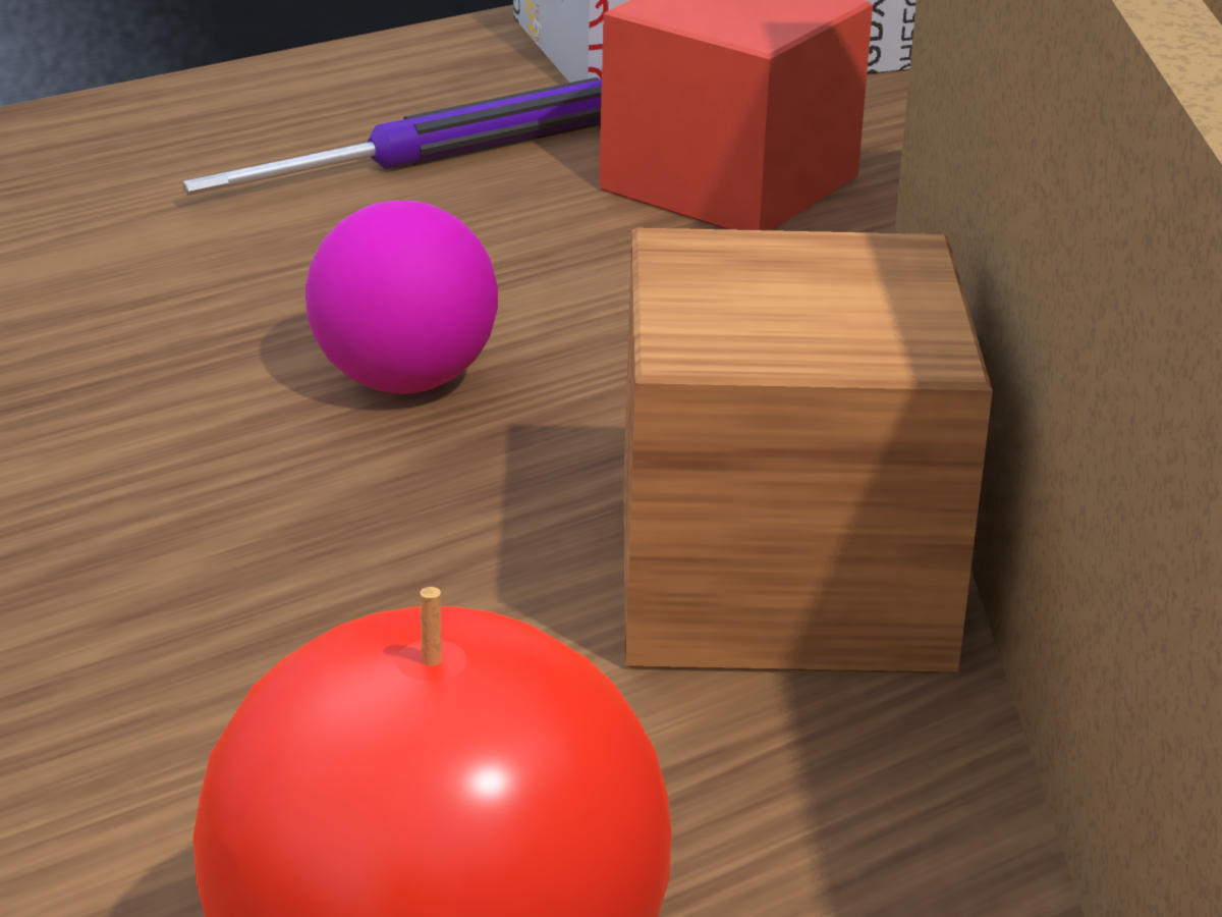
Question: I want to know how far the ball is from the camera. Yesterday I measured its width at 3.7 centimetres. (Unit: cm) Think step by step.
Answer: Physical span = 3.7 cm (from the question)
Endpoints: (306, 297), (497, 297)
Apparent span = 497 - 306 = 191 px
Focal length ≈ 2380 px
Distance from the camera = focal length * physical span / apparent span = 2380 * 3.7 / 191 = 46.1 cm
